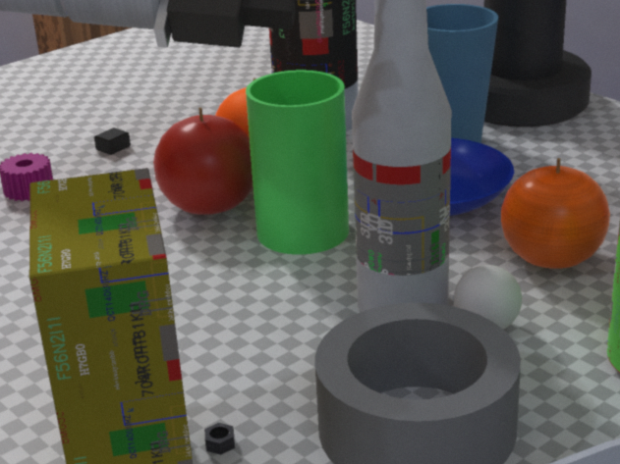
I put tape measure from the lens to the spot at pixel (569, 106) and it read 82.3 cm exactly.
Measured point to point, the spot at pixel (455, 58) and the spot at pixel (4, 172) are 30.5 cm apart.
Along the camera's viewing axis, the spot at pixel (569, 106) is 82.3 cm out.
